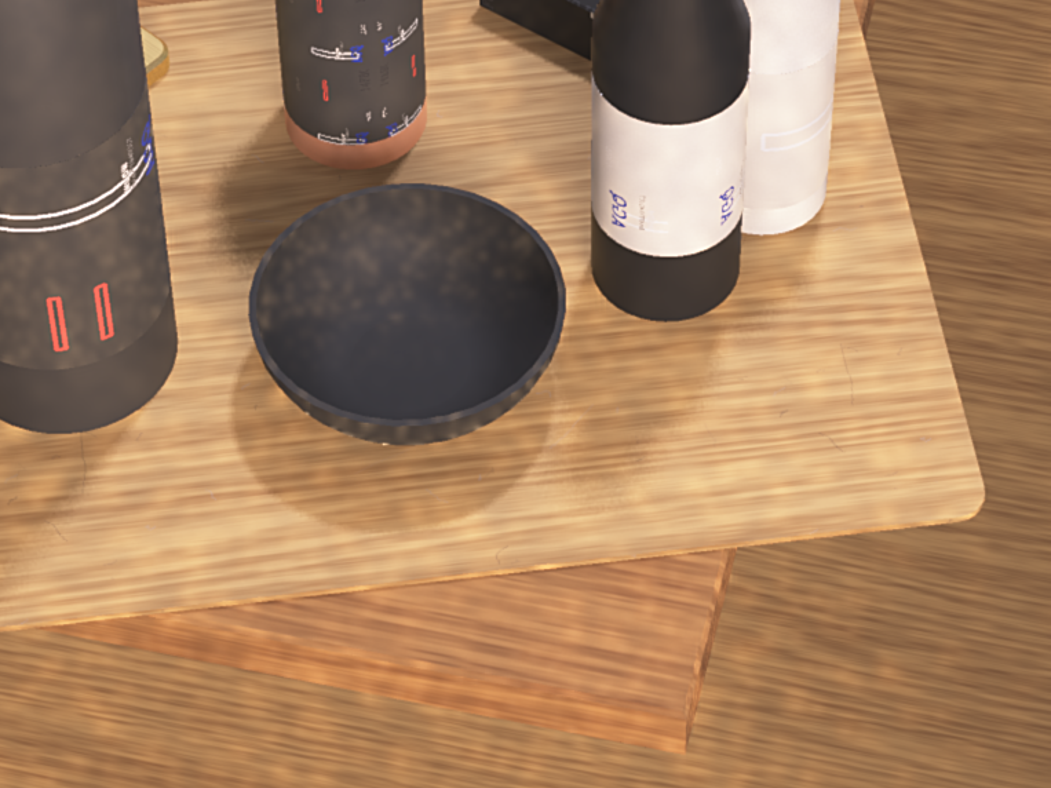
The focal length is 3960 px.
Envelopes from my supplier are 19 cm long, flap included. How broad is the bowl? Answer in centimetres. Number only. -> 12
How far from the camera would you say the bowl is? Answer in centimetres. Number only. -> 158
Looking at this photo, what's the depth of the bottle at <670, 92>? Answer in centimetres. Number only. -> 147
